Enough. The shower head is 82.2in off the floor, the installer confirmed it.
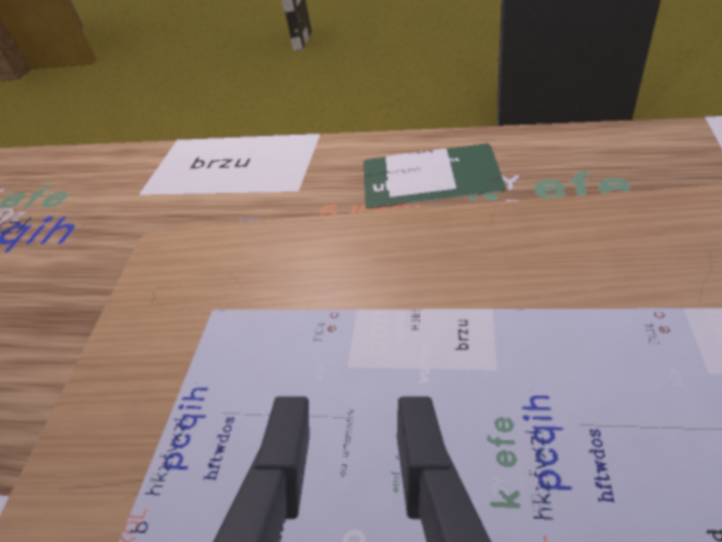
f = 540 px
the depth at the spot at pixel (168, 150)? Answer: About 16.5in.
